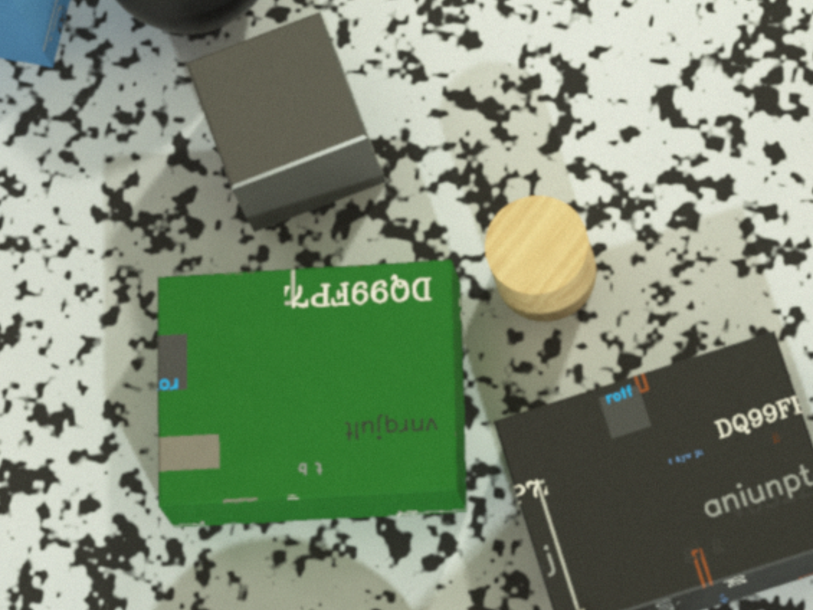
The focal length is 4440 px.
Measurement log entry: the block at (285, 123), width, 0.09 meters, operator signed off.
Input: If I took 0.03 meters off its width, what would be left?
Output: 0.06 meters
